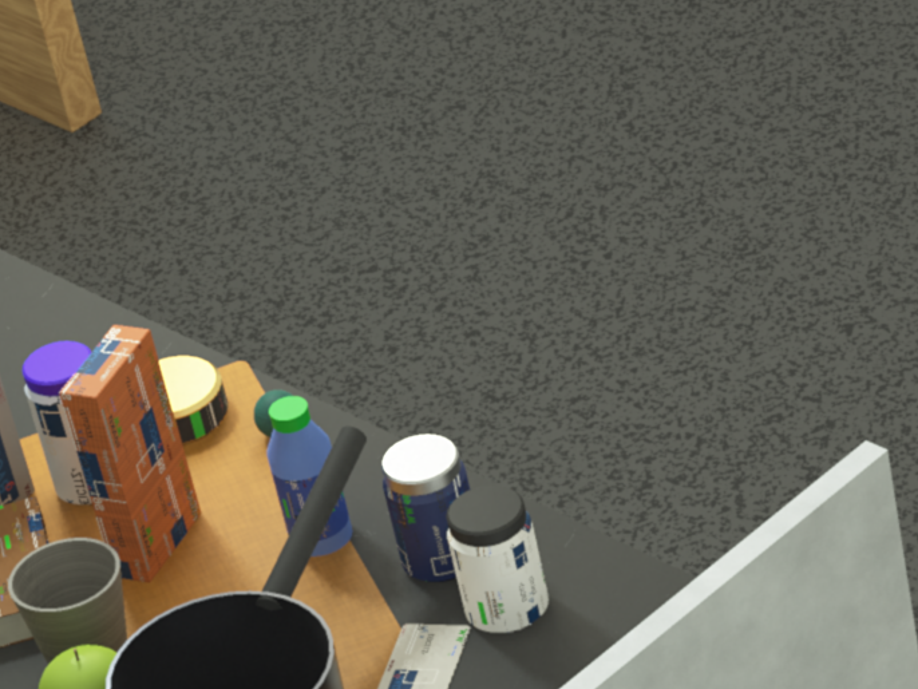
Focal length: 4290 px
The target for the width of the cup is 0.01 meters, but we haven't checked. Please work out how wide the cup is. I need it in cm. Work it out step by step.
Distance ≈ 324.1 cm
Endpoints: (17, 608), (123, 590)
Span in pixels = sqrt((123 - 17)^2 + (608 - 590)^2) = 108 px
Physical span = distance * span in pixels / focal length = 324.1 * 108 / 4290 = 8.2 cm
